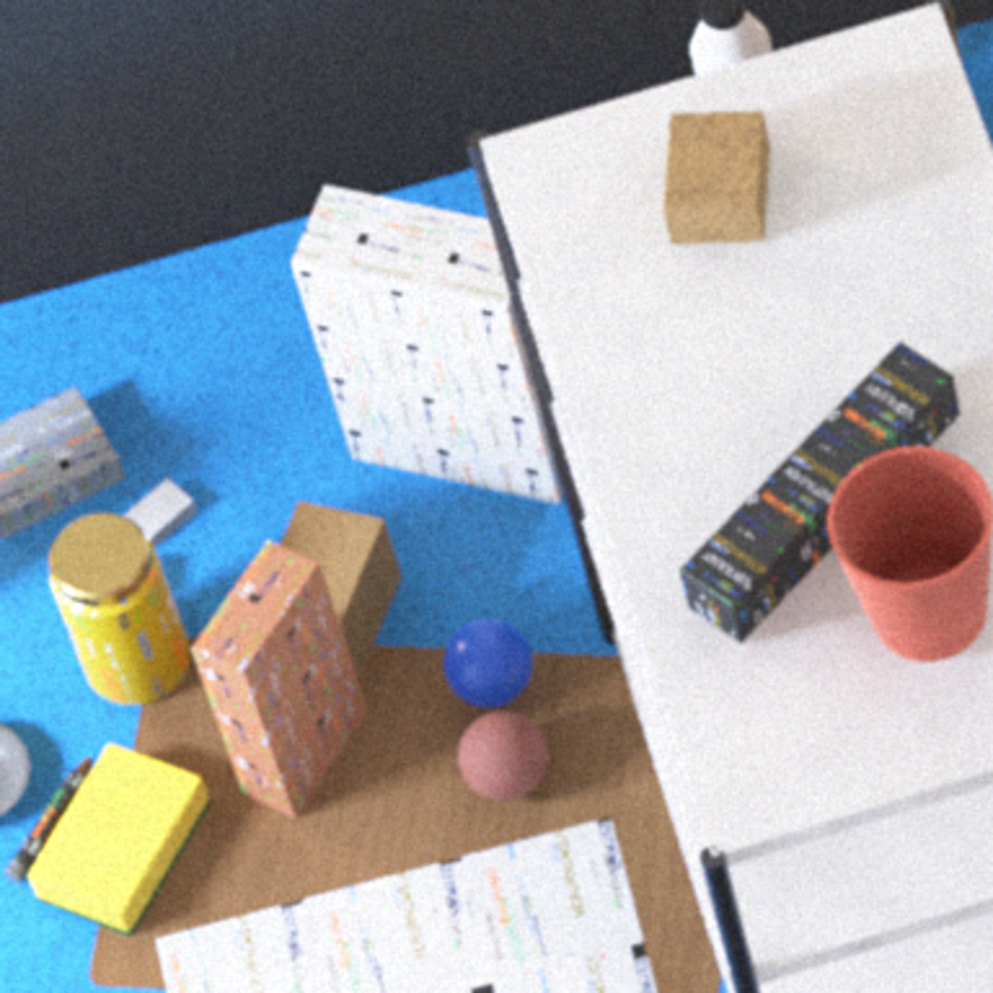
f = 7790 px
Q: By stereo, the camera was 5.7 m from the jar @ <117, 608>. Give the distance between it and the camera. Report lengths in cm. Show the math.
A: Depth ≈ 570.0 cm (as stated)
There's nothing to calculate: the depth is 570.0 cm.
